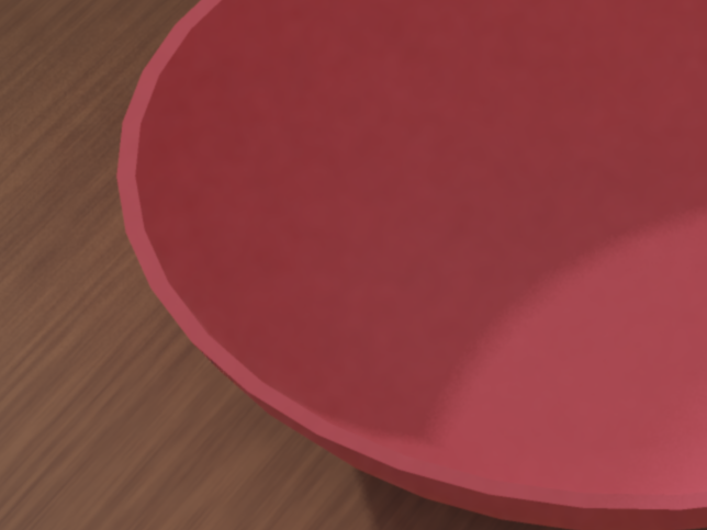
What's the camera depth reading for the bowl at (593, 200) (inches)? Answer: ~22.2 inches
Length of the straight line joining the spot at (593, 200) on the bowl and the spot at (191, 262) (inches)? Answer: ~3.3 inches
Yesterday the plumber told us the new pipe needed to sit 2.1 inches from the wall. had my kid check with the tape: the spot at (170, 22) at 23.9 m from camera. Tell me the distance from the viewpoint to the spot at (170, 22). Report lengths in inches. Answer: That 23.9 m doesn't fit this picture. I'd estimate 23.9 inches.
